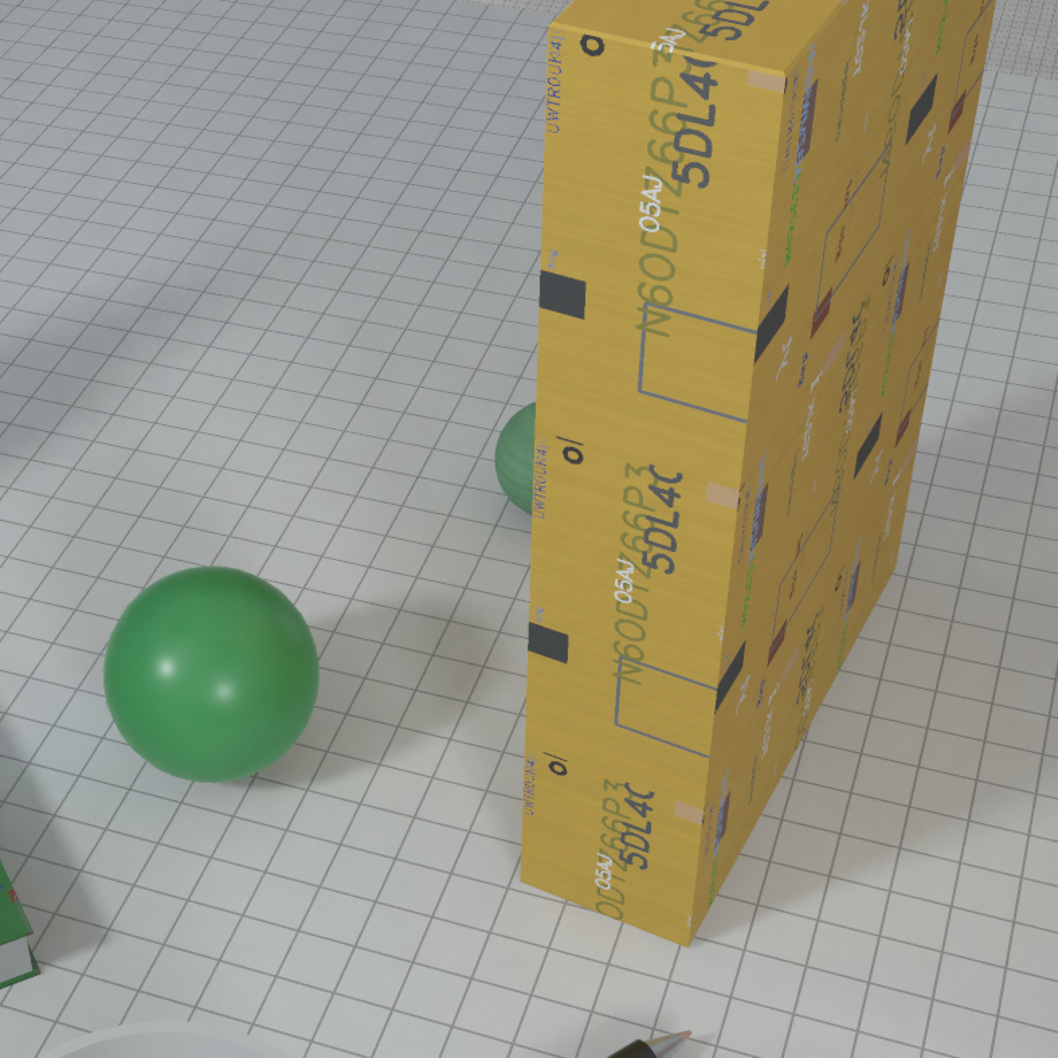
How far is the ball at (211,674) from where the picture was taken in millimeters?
630
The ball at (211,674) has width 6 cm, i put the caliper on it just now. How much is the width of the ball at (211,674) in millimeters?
60
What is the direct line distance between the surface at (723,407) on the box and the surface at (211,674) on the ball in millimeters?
183
